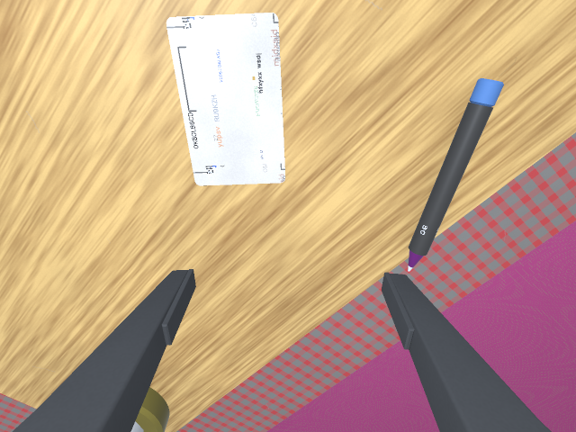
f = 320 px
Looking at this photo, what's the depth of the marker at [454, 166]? 0.17 m
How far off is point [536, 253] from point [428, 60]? 1.23 m
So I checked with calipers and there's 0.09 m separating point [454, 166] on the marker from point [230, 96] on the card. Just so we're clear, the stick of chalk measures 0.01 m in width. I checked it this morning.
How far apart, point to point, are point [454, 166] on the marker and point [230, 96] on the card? 0.09 m
